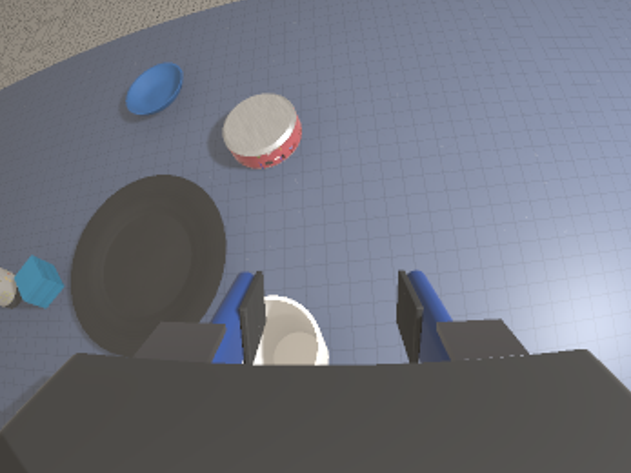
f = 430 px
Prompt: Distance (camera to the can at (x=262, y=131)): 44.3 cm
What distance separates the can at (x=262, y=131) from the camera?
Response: 44.3 cm

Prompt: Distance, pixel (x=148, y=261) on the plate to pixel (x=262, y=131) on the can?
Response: about 19.1 cm

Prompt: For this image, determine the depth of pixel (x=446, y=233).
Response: about 39.9 cm

